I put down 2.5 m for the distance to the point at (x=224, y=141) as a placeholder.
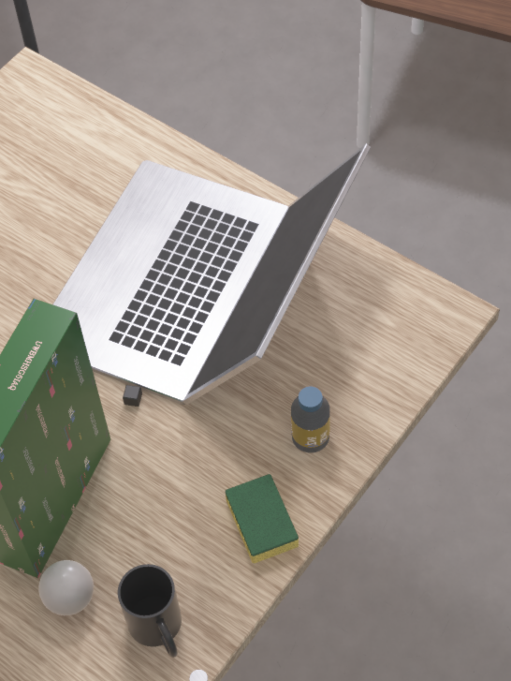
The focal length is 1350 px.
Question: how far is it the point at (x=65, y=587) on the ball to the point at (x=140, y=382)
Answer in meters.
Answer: 0.33 m

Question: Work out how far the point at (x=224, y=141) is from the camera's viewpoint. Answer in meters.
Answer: 3.08 m

